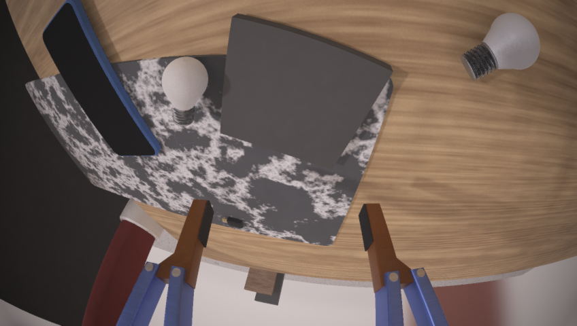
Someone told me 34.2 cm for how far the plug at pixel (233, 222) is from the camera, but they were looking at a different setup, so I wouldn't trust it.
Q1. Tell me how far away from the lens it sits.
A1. 25.2 cm

